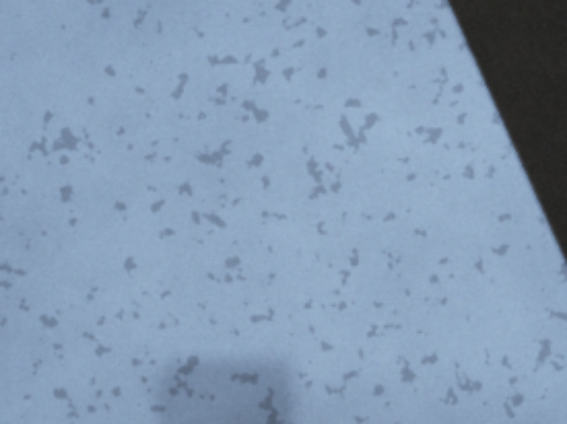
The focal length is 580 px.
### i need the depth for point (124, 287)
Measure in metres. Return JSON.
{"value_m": 0.257}

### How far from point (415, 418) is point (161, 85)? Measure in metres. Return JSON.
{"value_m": 0.178}

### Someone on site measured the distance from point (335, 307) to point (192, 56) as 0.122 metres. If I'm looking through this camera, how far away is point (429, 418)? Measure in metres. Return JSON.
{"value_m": 0.235}

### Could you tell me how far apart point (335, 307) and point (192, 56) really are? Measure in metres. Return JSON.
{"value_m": 0.122}

